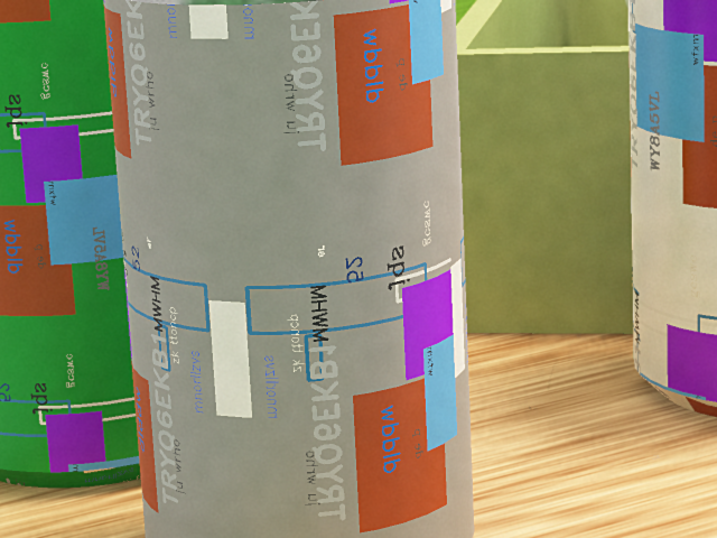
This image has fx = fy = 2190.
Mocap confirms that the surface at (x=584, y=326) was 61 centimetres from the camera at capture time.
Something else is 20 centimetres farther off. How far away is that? 81 centimetres.
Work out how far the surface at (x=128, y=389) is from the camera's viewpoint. 50.4 centimetres.
